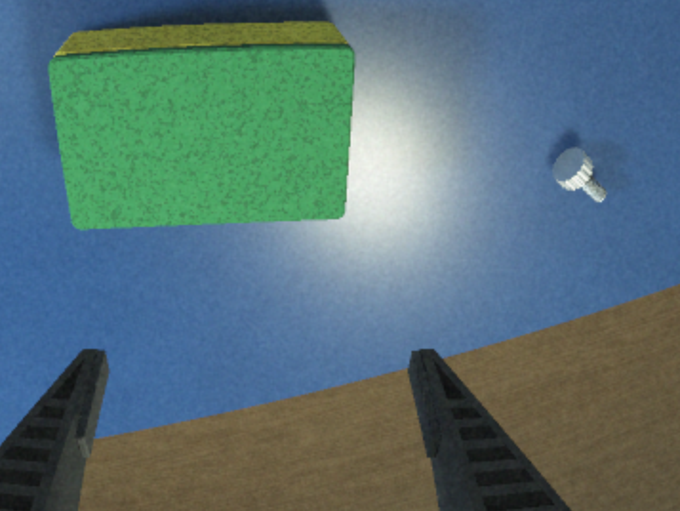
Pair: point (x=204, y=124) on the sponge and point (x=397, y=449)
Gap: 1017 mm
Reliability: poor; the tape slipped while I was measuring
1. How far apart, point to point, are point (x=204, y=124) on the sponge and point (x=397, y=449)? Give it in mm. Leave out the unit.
1324
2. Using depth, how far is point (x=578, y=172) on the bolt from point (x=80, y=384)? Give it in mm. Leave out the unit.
236
